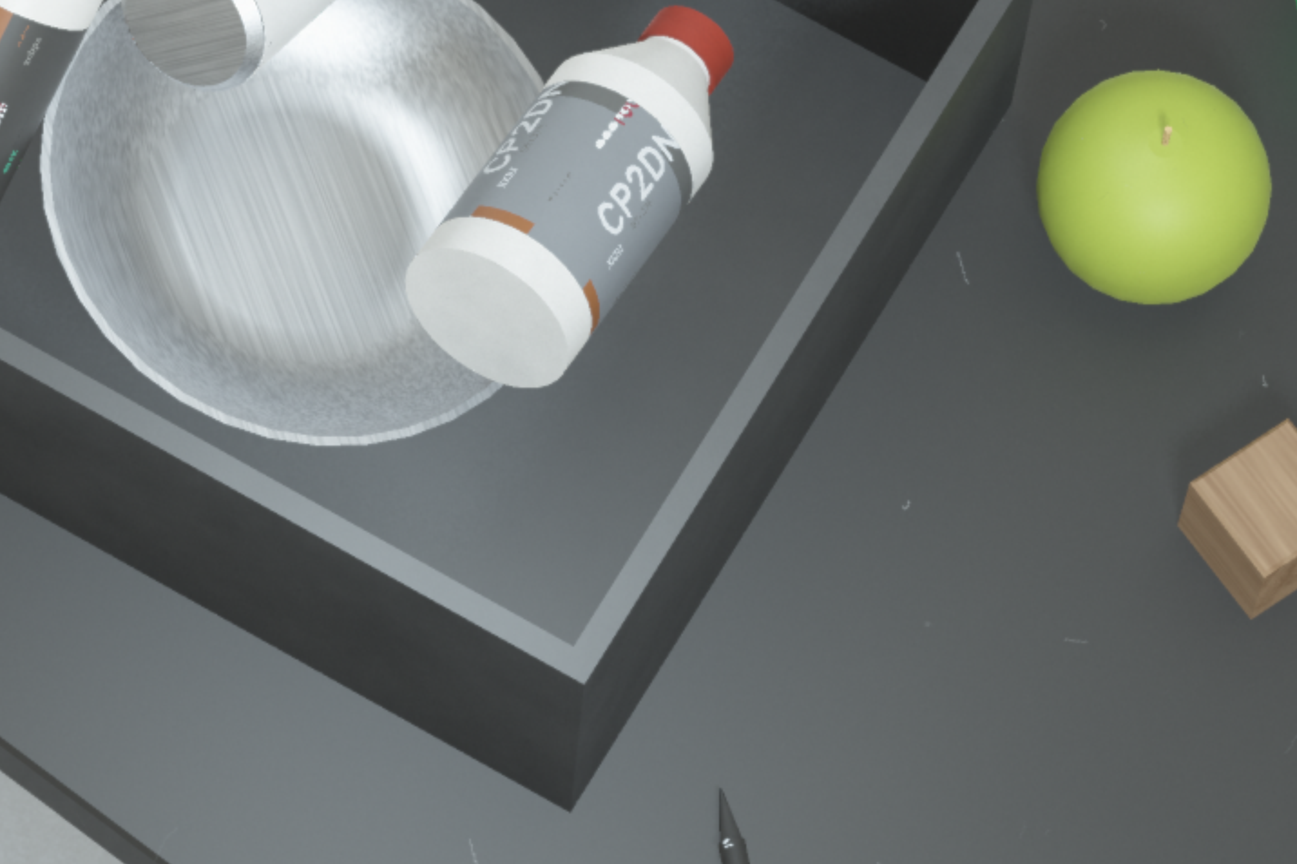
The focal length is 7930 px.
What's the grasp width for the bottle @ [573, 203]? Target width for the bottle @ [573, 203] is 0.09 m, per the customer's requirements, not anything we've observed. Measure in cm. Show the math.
Distance: about 255.4 cm
Edge pixels: (509, 135), (656, 244)
Size in the image = sqrt((656 - 509)^2 + (244 - 135)^2) = 183 px
Real size = distance * size in the image / focal length = 255.4 * 183 / 7930 = 5.9 cm
